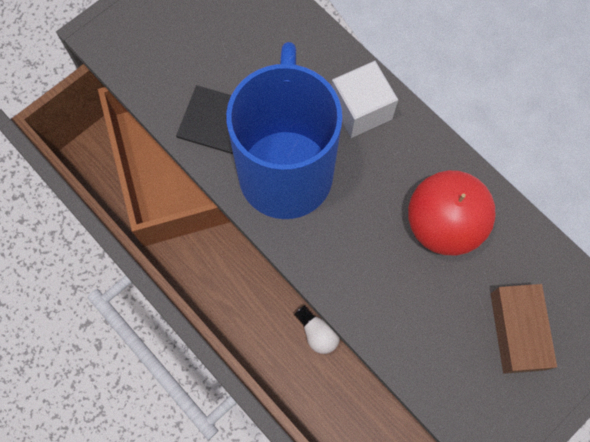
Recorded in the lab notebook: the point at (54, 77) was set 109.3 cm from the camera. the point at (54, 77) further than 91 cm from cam Yep
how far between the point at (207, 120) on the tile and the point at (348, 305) 23.9 cm
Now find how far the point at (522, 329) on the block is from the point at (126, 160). 49.5 cm
